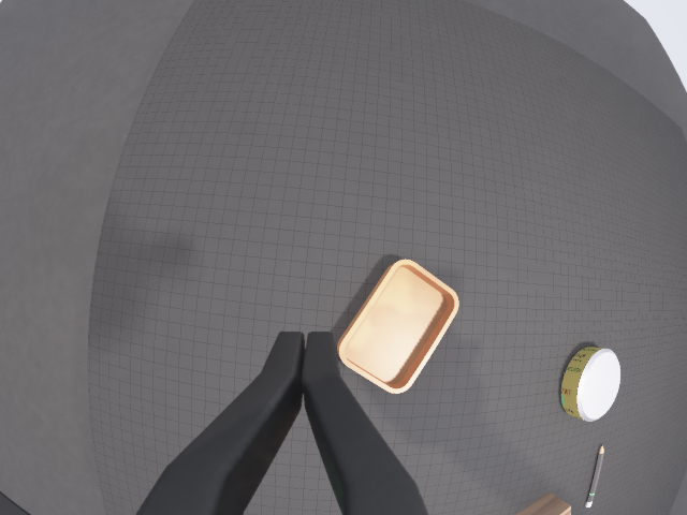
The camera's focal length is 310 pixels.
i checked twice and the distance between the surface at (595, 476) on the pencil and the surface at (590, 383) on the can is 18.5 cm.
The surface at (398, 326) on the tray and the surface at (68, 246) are 139.3 cm apart.
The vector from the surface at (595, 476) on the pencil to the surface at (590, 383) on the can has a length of 18.5 cm.
